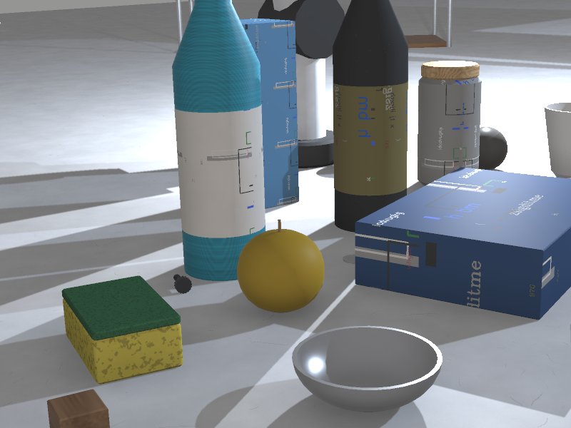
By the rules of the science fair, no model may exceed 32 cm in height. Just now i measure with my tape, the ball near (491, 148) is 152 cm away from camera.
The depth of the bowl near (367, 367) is 81.2 cm.
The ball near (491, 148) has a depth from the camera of 152 cm.
